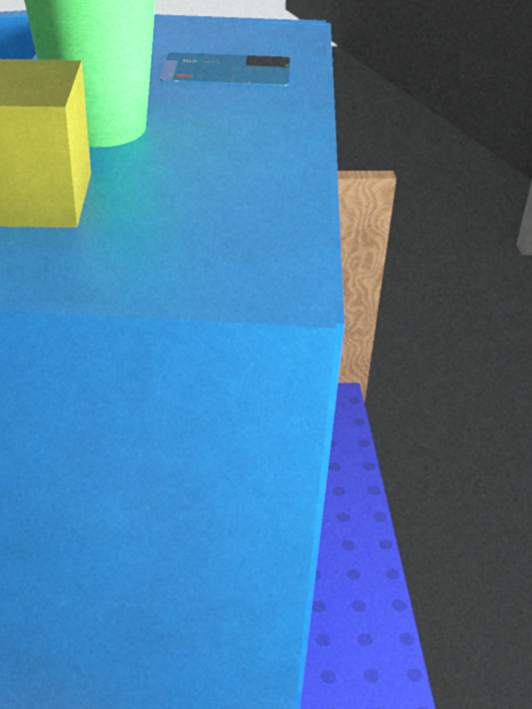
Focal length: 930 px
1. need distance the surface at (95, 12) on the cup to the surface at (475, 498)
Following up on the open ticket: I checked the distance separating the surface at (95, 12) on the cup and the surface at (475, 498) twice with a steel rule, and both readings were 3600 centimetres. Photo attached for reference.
3600 centimetres can't be right. It looks like about 179.9 centimetres.
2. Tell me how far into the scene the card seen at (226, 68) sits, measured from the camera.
Approximately 64.5 centimetres
